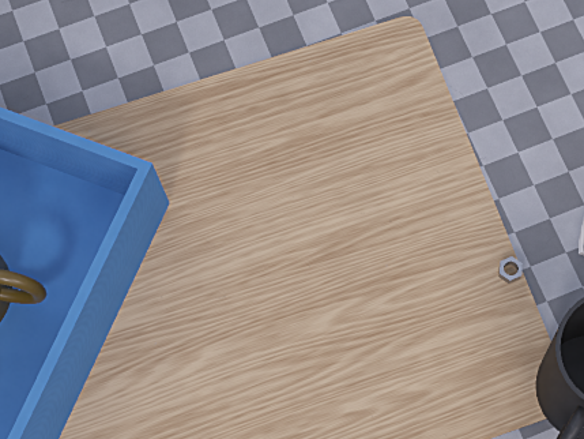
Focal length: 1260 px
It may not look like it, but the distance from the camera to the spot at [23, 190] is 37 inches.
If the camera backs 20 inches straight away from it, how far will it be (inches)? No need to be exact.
57 inches
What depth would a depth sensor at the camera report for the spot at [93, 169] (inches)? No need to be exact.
36 inches
